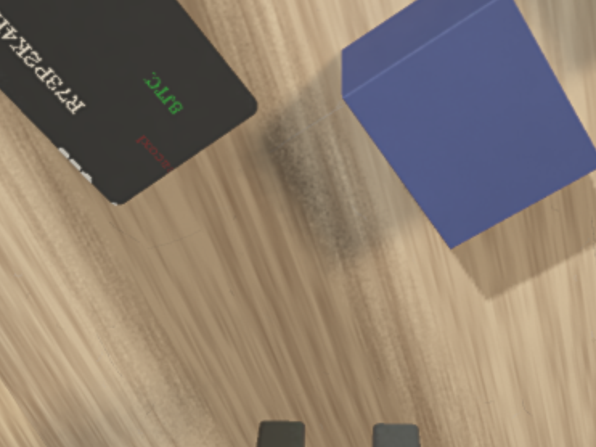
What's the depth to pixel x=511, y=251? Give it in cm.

about 21.8 centimeters

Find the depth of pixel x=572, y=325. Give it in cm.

about 23.1 centimeters

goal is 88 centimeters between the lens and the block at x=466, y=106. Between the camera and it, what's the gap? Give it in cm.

about 15.8 centimeters

